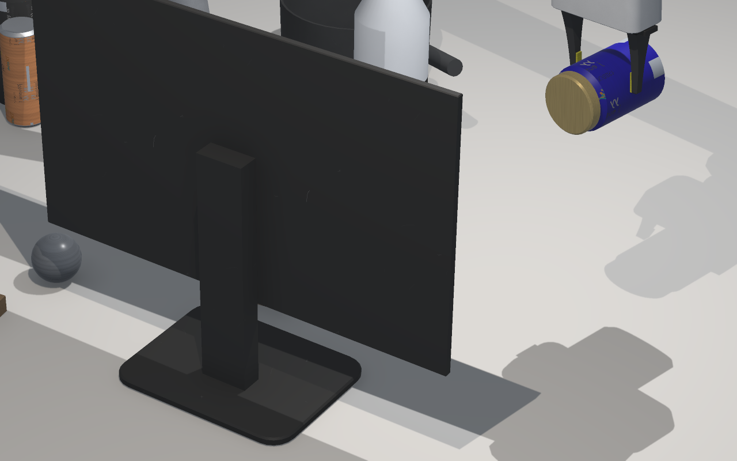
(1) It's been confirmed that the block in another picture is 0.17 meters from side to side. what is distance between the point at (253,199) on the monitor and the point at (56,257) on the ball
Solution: About 0.35 meters.
